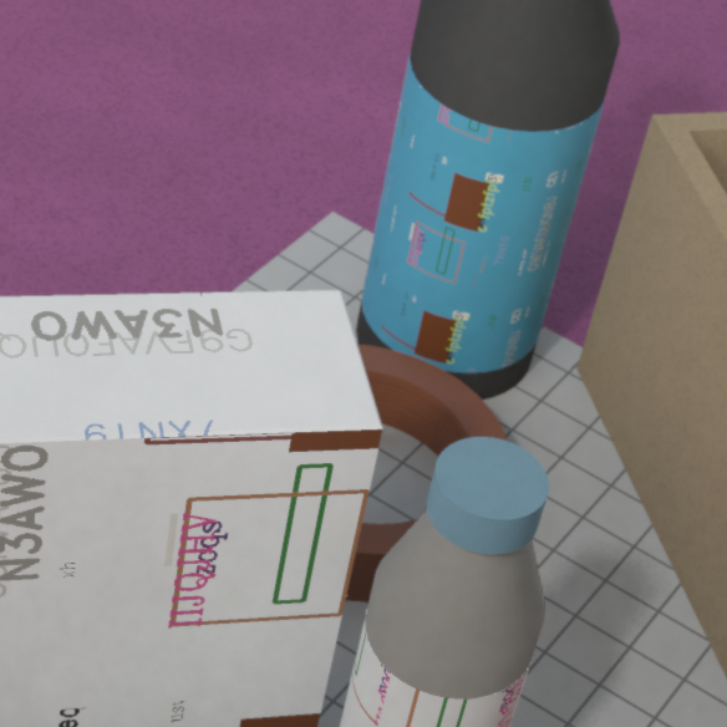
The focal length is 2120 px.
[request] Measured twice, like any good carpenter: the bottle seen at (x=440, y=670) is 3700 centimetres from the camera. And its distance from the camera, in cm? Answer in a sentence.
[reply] That 3700 centimetres doesn't fit this picture. I'd estimate 56.2 centimetres.
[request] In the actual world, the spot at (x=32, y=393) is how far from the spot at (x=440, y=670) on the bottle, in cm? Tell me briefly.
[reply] Roughly 13 centimetres in a straight line.
